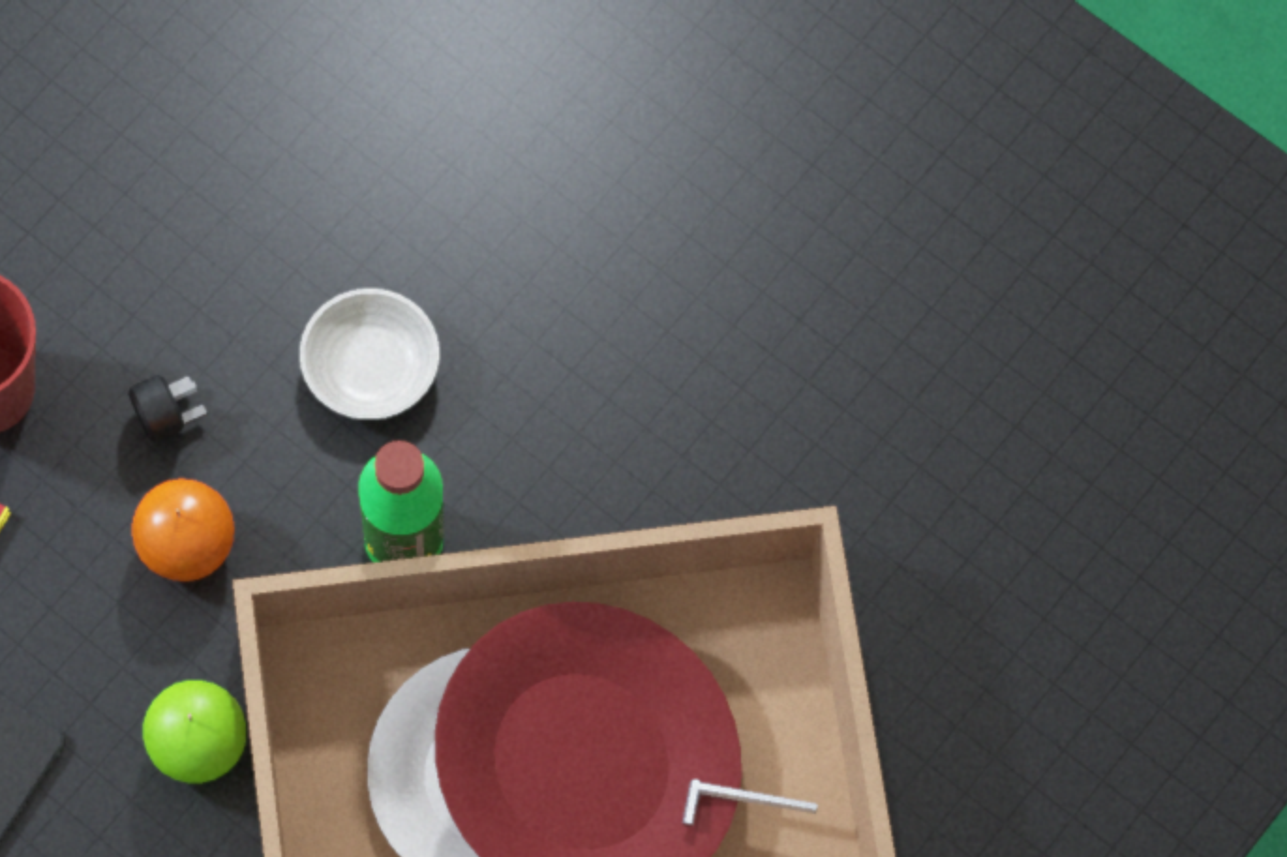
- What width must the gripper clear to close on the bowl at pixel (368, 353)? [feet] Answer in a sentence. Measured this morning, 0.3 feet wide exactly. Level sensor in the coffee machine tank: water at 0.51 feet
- Edge to edge, the bowl at pixel (368, 353) spans 0.3 feet.
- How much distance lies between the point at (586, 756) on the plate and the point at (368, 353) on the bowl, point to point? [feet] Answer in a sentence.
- In the real scene, the point at (586, 756) on the plate and the point at (368, 353) on the bowl are separated by 1.1 feet, point to point.
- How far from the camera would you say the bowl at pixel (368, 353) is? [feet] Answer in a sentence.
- The depth of the bowl at pixel (368, 353) is 6.9 feet.
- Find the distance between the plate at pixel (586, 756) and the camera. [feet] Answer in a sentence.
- The range from the camera to the plate at pixel (586, 756) is 6.6 feet.
